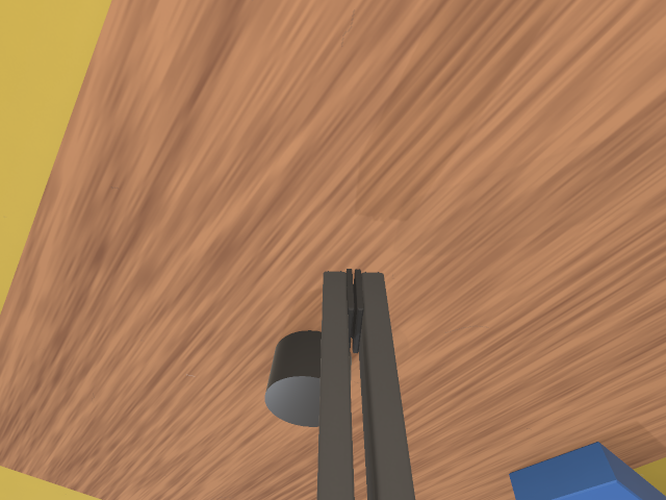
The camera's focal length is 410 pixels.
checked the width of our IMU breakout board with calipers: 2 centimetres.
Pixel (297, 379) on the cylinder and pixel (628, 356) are 14.7 centimetres apart.
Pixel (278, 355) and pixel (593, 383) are 15 centimetres apart.
